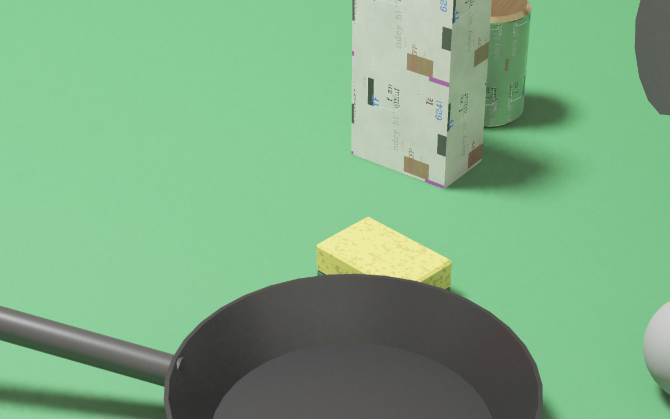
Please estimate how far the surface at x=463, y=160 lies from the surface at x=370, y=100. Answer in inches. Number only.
3.7
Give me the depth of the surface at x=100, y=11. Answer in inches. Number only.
58
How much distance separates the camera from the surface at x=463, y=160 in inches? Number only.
46.4
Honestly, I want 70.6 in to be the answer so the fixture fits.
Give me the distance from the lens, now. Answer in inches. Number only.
46.4
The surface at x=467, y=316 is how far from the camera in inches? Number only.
37.5
